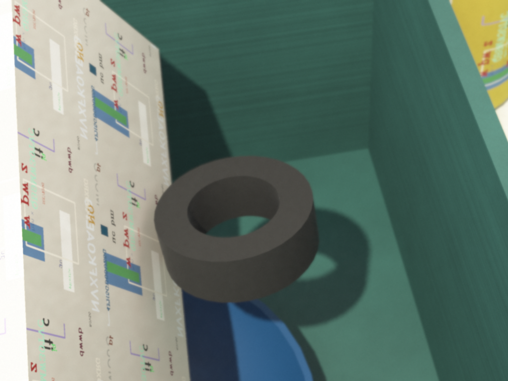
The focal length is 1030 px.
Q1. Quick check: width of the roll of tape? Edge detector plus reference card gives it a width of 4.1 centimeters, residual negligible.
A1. 4.1 centimeters

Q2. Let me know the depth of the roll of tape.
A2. 26 centimeters

